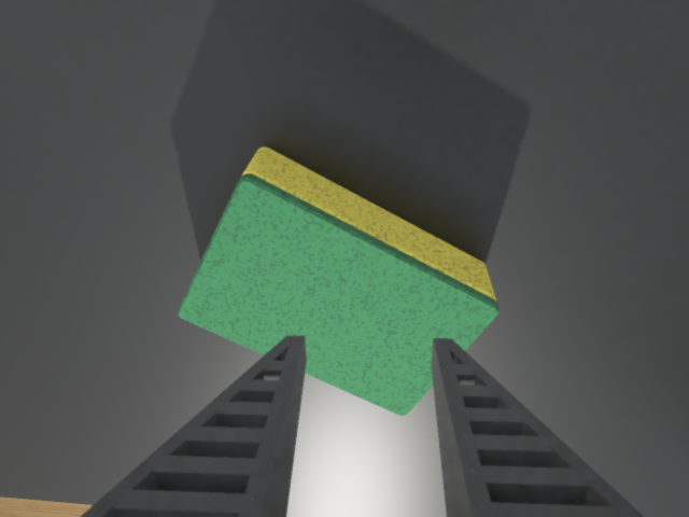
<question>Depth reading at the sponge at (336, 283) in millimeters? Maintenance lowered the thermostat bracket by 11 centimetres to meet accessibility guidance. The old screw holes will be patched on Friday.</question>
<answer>202 mm</answer>
